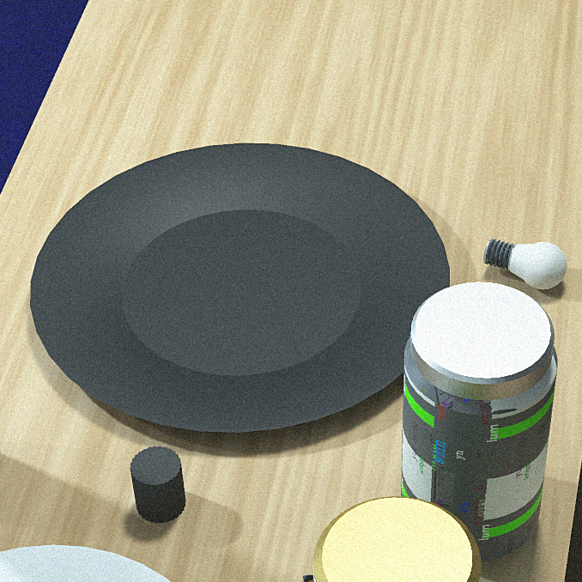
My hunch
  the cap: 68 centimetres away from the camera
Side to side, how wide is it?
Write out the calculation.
Depth ≈ 86.6 cm
Opposite edges: (133, 488), (183, 480)
Span in pixels = √((183 − 133)² + (488 − 480)²) = 51 px
Focal length ≈ 1660 px
True span = depth × span in pixels ÷ focal length = 86.6 × 51 ÷ 1660 = 2.7 cm
